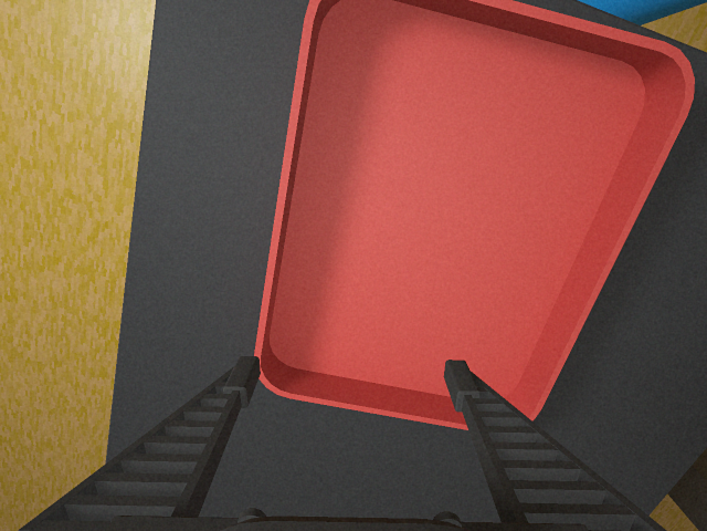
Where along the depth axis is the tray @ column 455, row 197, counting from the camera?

30 centimeters

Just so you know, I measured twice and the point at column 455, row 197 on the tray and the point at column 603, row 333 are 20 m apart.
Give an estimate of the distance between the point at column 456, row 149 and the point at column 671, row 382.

32 centimeters

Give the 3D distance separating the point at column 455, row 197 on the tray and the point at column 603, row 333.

I think there's been a mix-up: it looks like 19.8 centimeters, not 20 m.

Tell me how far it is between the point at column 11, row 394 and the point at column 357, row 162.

171.6 centimeters

